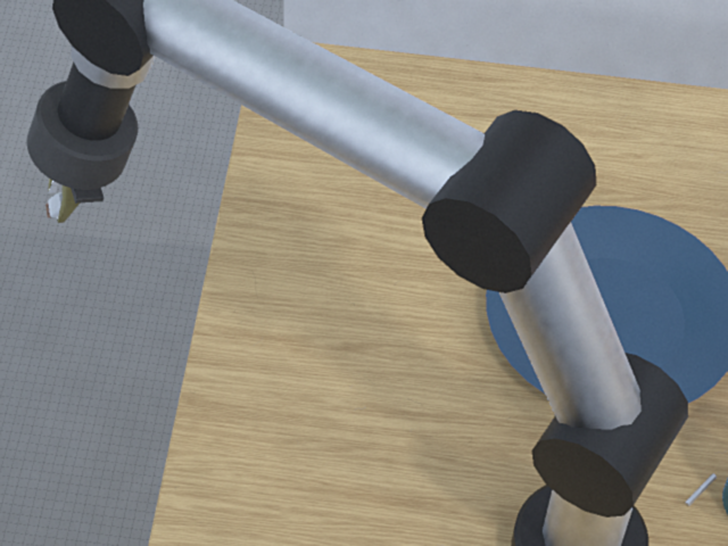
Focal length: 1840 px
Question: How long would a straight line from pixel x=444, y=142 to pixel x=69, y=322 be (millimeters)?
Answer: ~1365 millimetres.

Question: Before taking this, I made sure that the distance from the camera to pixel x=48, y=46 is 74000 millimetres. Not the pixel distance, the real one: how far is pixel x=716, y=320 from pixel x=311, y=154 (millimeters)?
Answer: ~402 millimetres.

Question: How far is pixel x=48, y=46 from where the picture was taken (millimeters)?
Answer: About 2763 millimetres, going by the photo. Is 74000 millimetres a typo?

